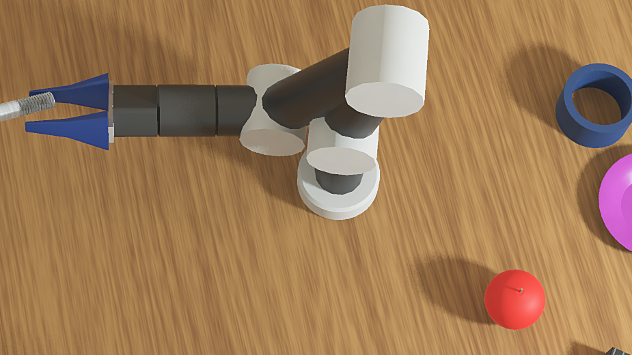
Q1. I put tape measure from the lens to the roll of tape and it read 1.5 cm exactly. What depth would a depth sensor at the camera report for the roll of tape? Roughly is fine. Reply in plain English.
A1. That 1.5 cm doesn't fit this picture. I'd estimate 1.5 metres.

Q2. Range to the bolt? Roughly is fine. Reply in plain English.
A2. Around 1.3 metres.

